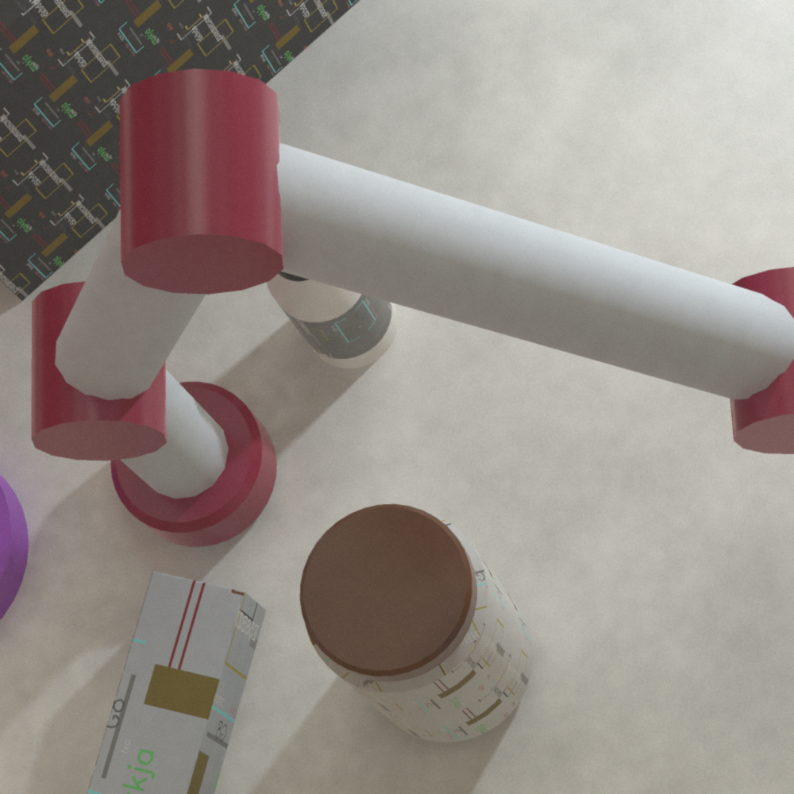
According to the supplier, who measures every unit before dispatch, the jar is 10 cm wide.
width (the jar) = 10 cm
